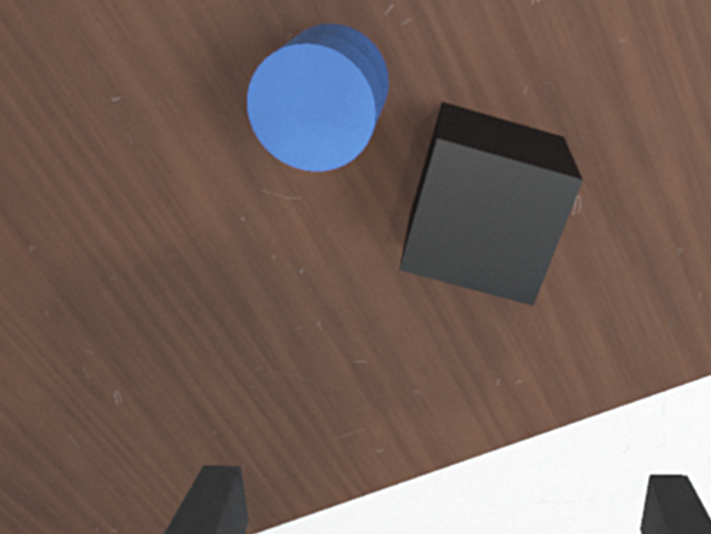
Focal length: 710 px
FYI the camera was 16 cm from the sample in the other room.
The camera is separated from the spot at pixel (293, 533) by 31 cm.
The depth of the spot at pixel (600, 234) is 23 cm.
